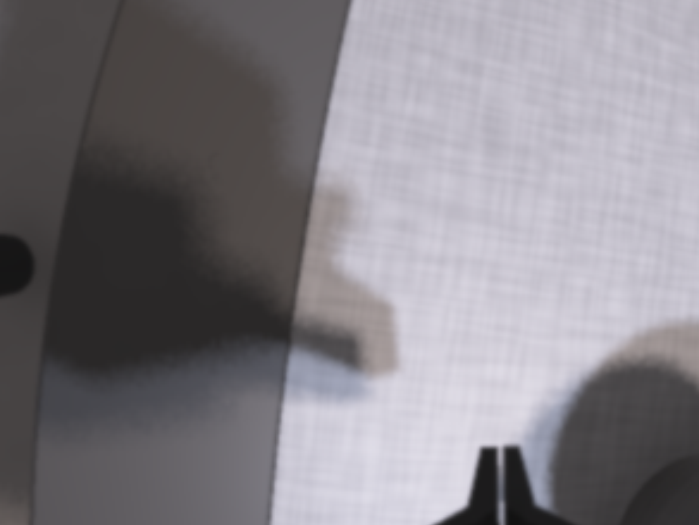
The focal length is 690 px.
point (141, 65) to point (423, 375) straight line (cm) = 12.1
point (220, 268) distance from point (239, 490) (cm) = 6.4
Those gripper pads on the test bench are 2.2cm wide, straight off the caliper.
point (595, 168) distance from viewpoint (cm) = 21.1
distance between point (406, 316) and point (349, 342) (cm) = 1.8
